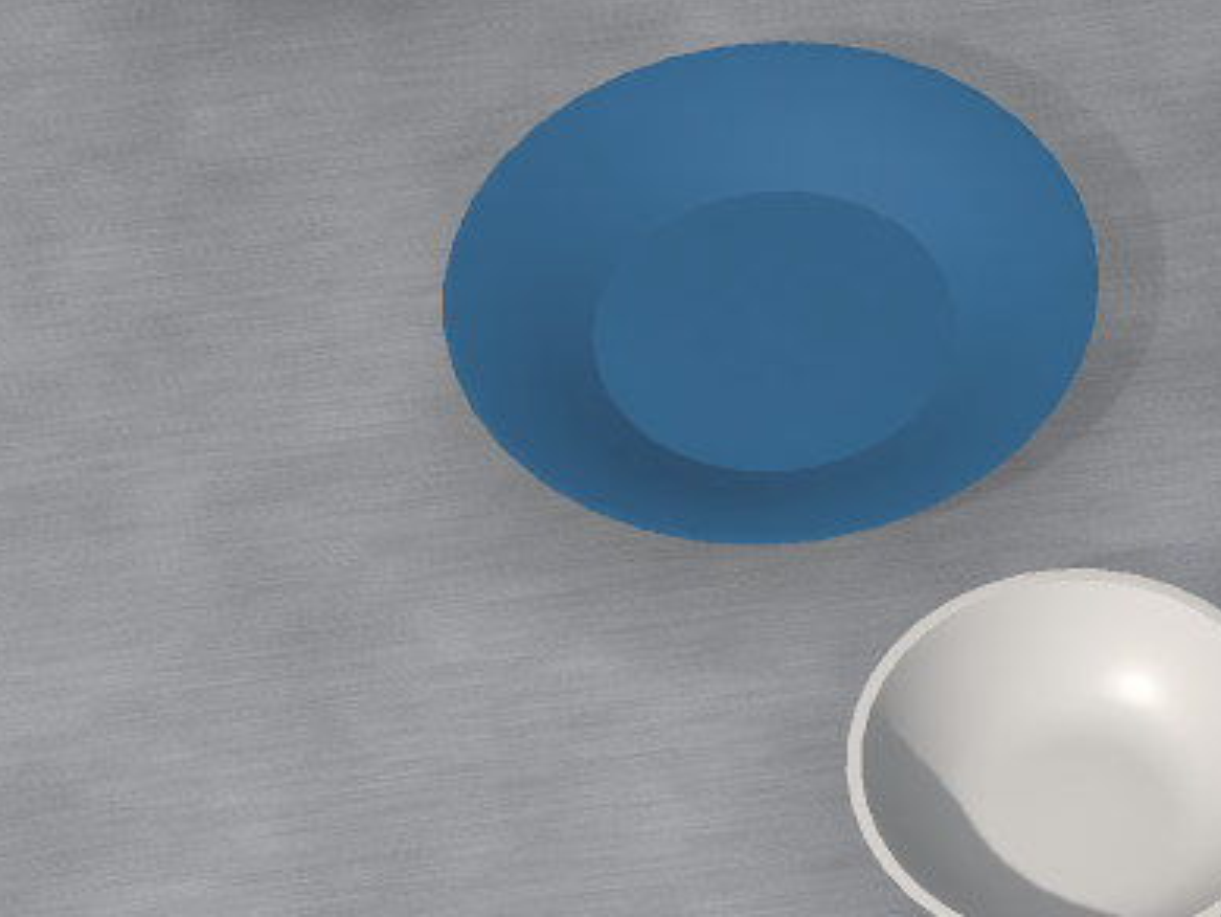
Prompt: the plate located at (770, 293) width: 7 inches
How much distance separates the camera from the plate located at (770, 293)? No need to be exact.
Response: About 48 inches.

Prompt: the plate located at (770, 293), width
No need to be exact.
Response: 7 inches.

